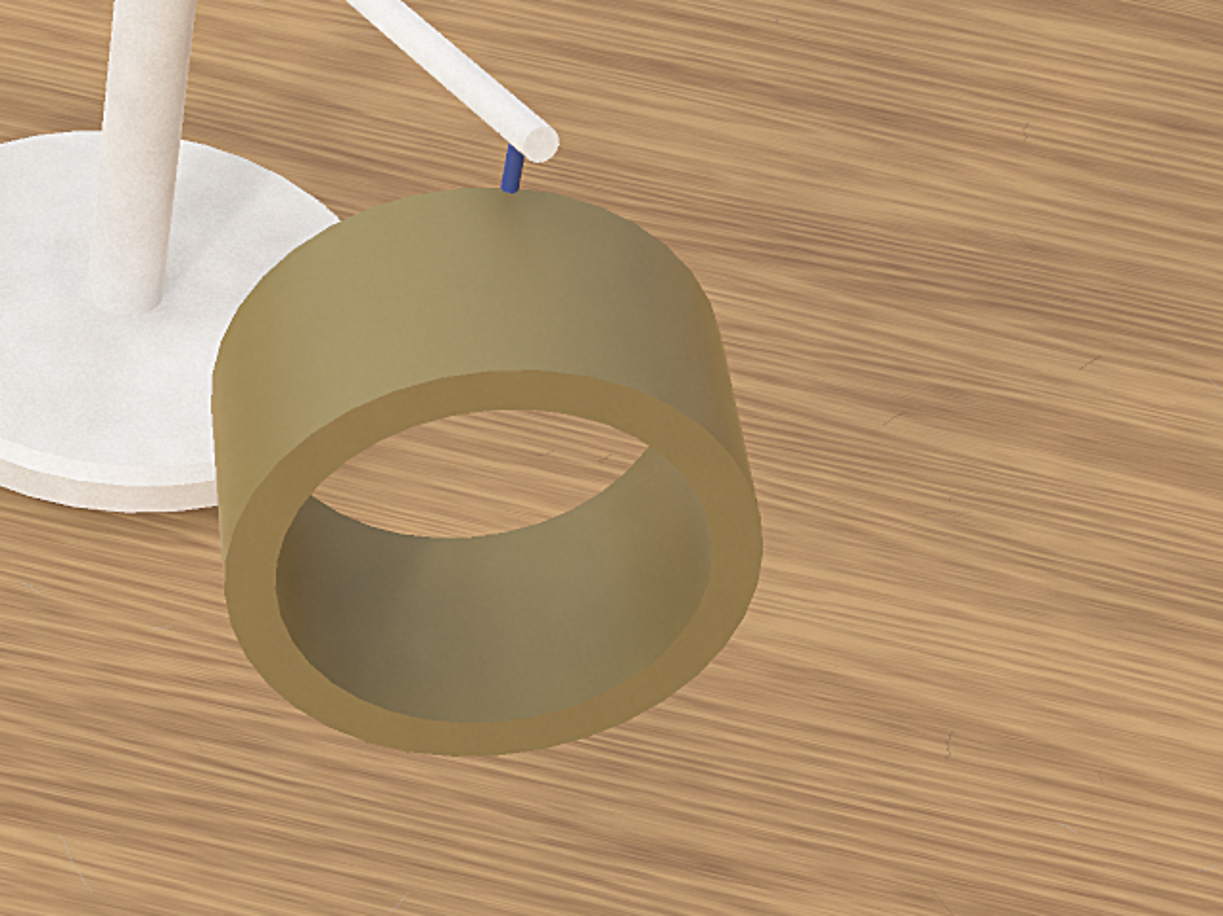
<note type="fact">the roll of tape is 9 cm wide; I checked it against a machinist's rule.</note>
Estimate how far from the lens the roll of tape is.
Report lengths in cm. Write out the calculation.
Physical size = 9.0 cm, as given
Edge pixels: (220, 508), (740, 434)
Size in the image = sqrt((740 - 220)^2 + (508 - 434)^2) = 525 px
Focal length ≈ 3920 px
Distance from the camera = focal length * physical size / size in the image = 3920 * 9.0 / 525 = 67.2 cm
